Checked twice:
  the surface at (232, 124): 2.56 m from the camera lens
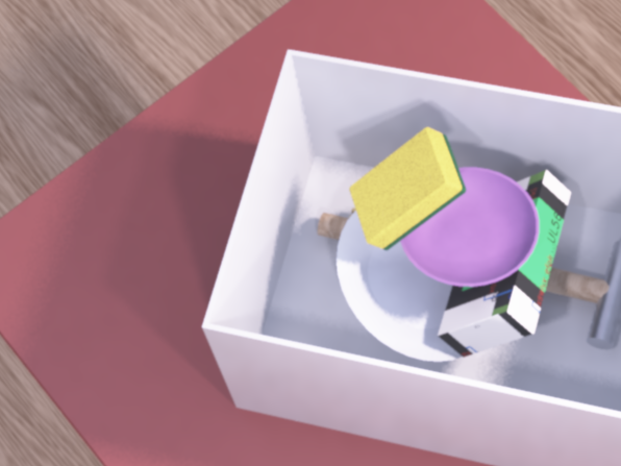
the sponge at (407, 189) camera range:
2.23 m.
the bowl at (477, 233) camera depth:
2.29 m.
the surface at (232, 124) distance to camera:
2.56 m.
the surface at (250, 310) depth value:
2.34 m.
